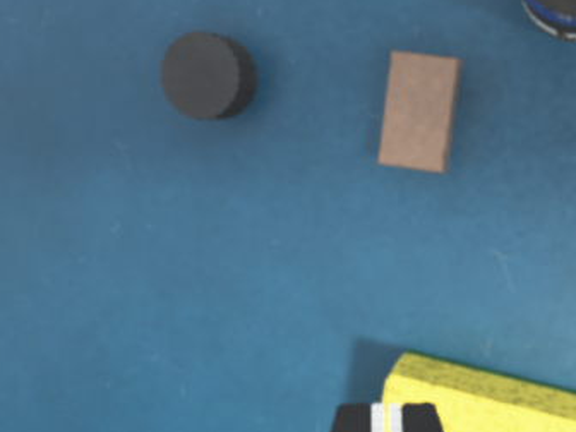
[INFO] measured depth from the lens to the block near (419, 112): 312 mm.
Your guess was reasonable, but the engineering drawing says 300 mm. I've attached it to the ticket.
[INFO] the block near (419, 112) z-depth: 300 mm.
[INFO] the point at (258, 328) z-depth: 359 mm.
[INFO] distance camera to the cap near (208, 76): 328 mm.
